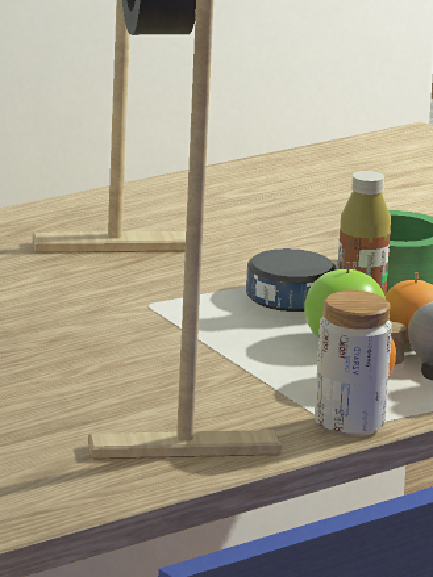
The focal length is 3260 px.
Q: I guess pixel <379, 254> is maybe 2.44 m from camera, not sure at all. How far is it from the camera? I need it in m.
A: 3.05 m
